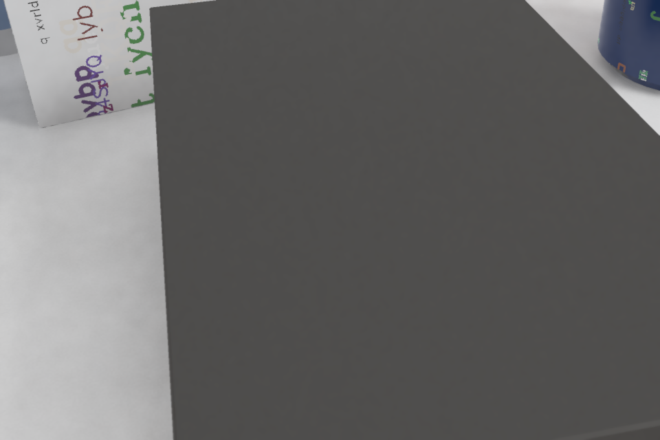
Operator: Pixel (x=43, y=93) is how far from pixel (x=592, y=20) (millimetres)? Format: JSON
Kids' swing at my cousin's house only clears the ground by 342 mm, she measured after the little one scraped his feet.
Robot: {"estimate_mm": 299}
